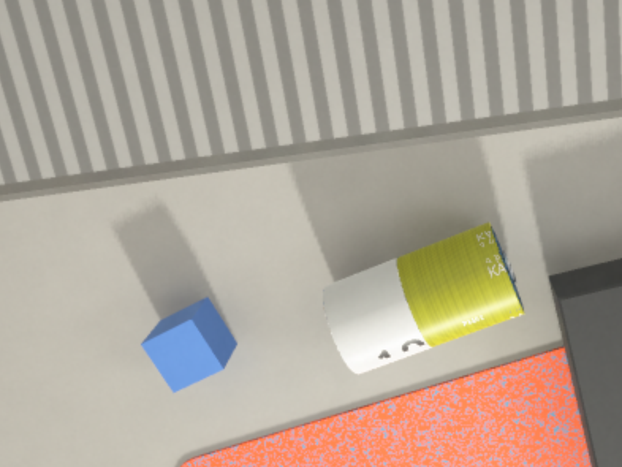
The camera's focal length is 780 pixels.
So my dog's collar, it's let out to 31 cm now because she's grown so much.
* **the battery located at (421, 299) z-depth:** 24.7 cm.
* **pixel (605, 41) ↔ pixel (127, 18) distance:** 61.4 cm.
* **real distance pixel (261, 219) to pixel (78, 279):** 7.5 cm.
